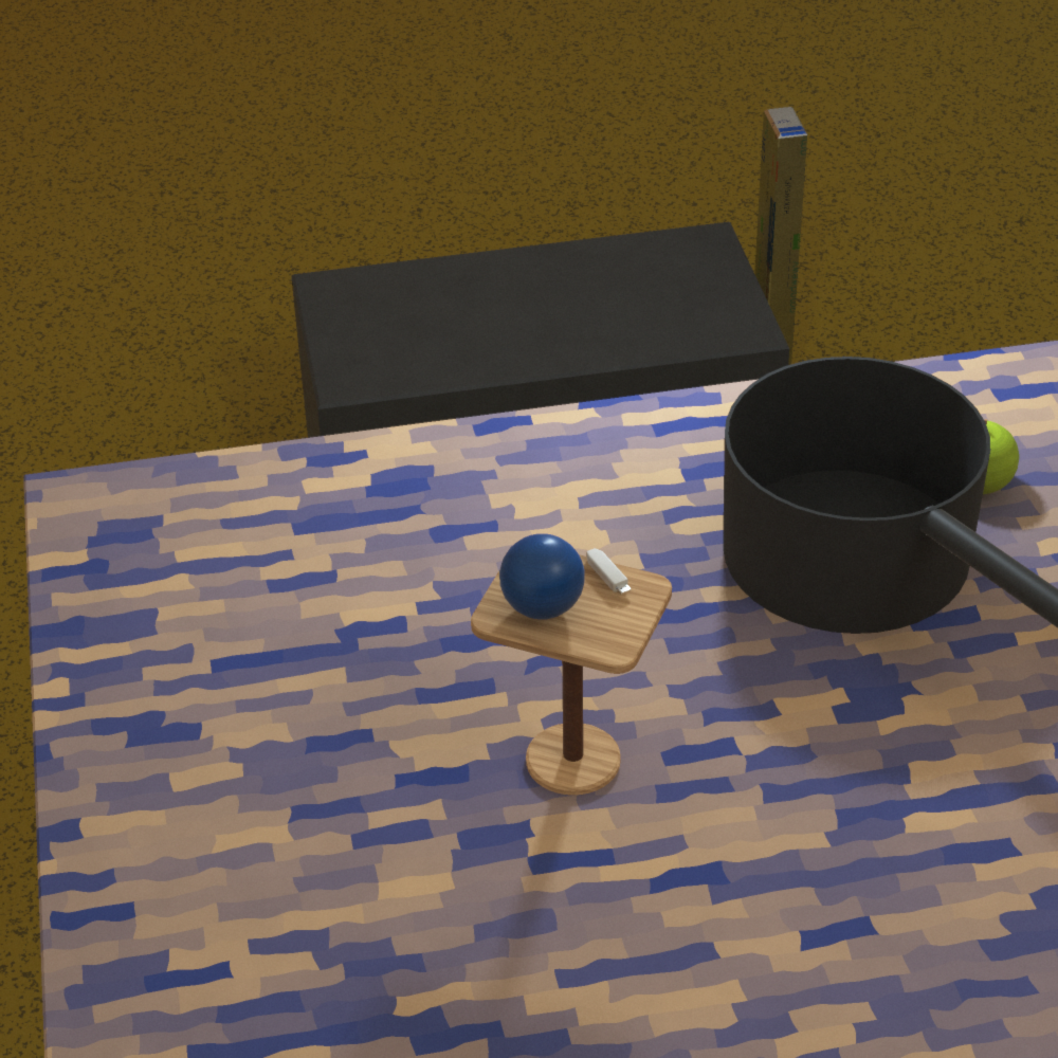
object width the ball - 6cm
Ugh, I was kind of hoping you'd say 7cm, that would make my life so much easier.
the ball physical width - 6cm
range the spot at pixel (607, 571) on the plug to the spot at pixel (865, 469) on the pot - 40cm
